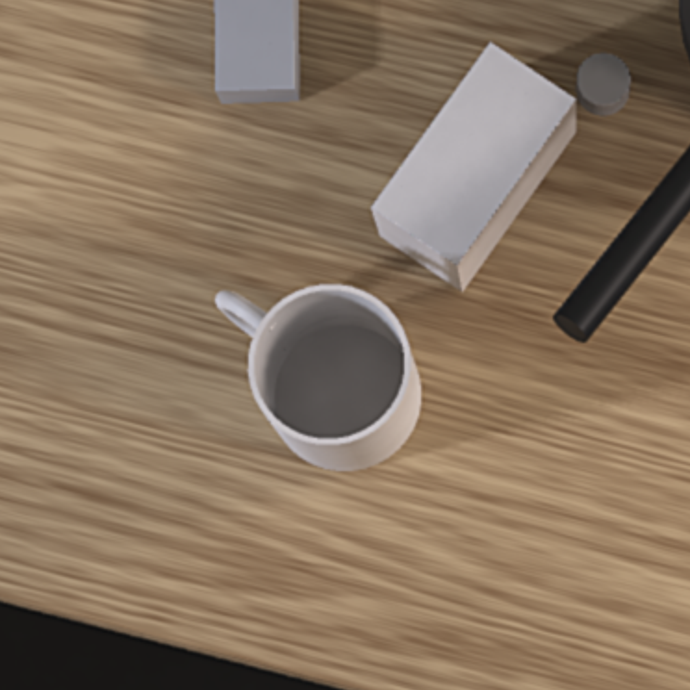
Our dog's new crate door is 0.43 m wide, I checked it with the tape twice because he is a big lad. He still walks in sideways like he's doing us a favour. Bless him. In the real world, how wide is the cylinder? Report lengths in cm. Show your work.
Distance: about 151.4 cm
Endpoints: (577, 84), (629, 84)
Span in the image = 629 - 577 = 52 px
Focal length: about 2710 px
True span = distance * span in the image / focal length = 151.4 * 52 / 2710 = 2.9 cm
